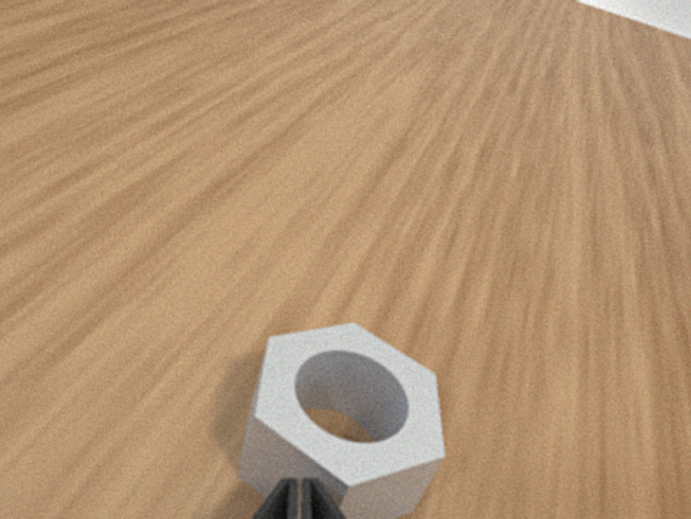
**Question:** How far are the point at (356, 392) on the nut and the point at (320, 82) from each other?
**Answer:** 0.208 m.

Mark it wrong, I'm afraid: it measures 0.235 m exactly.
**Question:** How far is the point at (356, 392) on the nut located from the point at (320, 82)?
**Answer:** 0.235 m.

